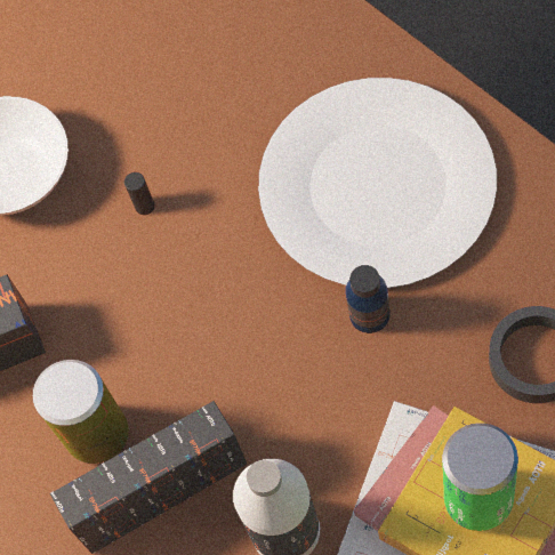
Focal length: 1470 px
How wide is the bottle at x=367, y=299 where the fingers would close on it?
Just about 0.04 m.

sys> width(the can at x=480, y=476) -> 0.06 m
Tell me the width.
0.06 m wide.

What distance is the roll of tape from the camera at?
It's 1.46 m away.

